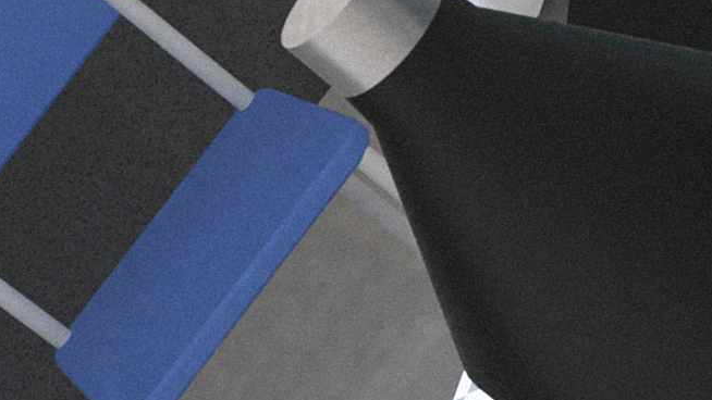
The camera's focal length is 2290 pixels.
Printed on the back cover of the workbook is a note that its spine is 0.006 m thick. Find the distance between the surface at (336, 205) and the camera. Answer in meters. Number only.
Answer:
3.789
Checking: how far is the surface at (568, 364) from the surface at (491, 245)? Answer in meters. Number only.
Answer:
0.028
